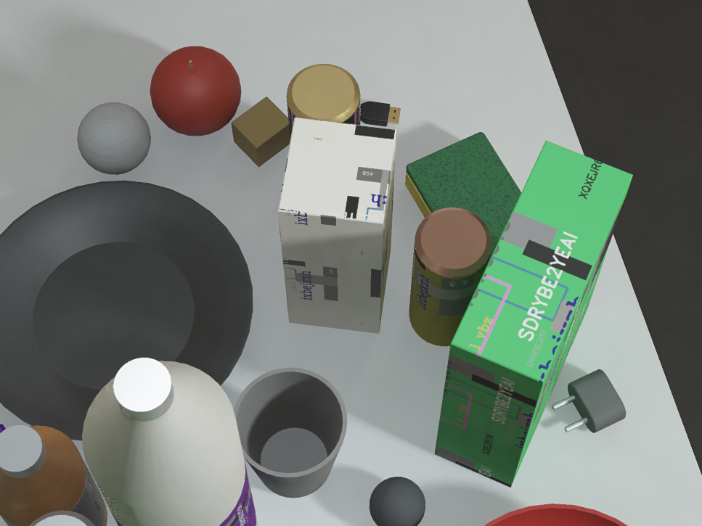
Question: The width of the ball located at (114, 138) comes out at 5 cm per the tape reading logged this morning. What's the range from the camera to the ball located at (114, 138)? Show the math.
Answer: Actual size ≈ 5.0 cm (your figure)
Endpoints: (77, 138), (150, 138)
Size in the image = 150 - 77 = 73 px
Focal length ≈ 1530 px
Depth = focal length · actual size / size in the image = 1530 · 5.0 / 73 = 104.8 cm
